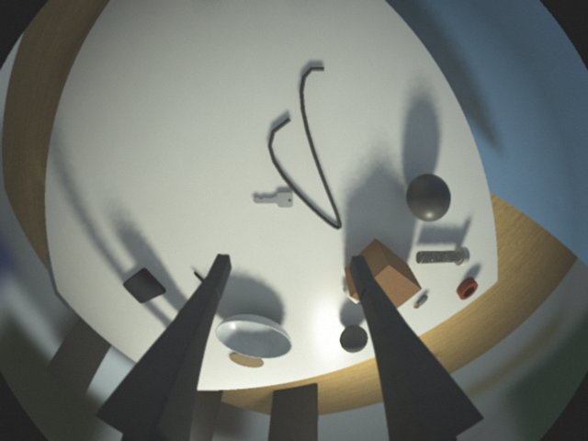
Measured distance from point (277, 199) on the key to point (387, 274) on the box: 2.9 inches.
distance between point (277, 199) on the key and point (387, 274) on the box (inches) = 2.9
